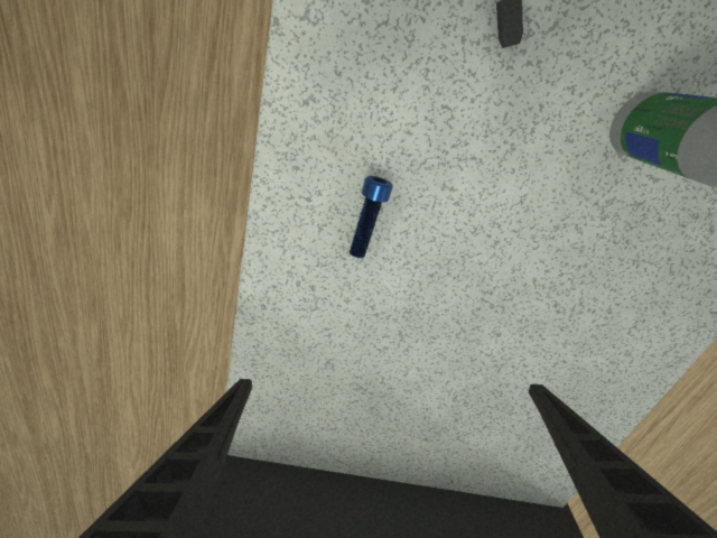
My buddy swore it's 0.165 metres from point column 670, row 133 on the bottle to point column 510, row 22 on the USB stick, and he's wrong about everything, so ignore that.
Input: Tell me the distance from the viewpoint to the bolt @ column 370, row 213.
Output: About 0.325 metres from the camera.
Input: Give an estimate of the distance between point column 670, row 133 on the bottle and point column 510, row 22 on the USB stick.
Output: The distance is about 0.131 metres.
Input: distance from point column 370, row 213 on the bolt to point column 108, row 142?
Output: Just about 0.976 metres.
